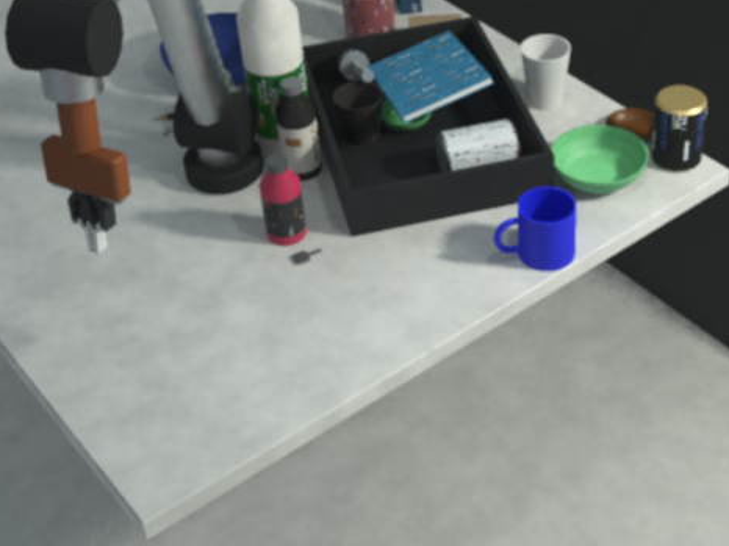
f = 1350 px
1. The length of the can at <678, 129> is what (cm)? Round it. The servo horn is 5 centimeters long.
Around 12 centimeters
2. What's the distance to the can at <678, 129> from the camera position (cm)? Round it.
Around 194 centimeters
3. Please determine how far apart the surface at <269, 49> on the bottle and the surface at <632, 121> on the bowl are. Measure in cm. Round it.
Around 57 centimeters
